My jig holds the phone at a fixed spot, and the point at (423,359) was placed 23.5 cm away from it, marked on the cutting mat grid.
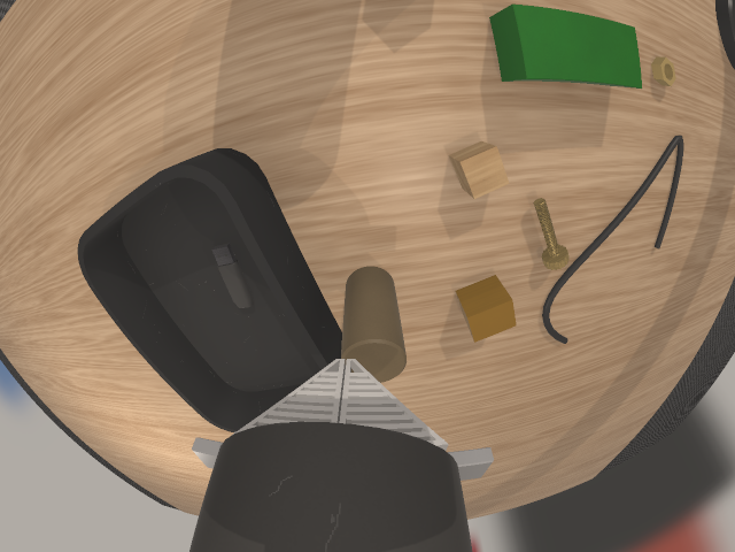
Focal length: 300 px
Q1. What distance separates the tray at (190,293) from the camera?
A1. 19.4 cm.

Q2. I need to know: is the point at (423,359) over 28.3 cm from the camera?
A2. No.

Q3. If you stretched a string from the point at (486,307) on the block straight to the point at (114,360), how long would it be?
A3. 37 cm.

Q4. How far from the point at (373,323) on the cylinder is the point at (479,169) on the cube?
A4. 9.2 cm.

